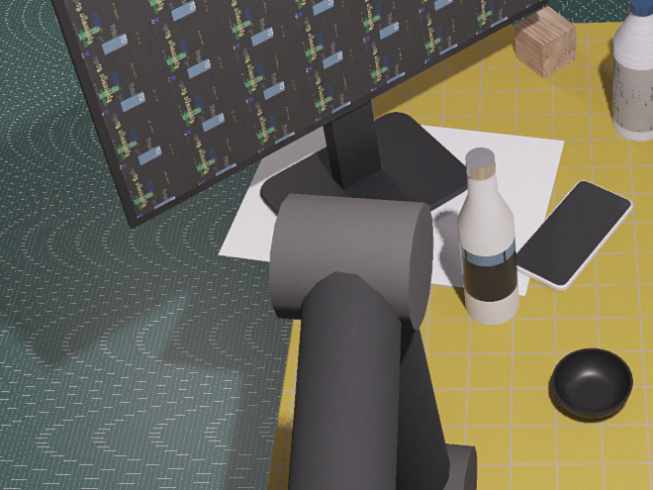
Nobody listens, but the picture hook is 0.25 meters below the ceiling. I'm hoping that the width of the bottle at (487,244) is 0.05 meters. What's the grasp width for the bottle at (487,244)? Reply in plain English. The bottle at (487,244) measures 0.06 meters across.
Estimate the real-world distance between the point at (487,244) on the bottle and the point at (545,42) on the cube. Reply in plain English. The Euclidean distance from the point at (487,244) on the bottle to the point at (545,42) on the cube measures 0.42 meters.
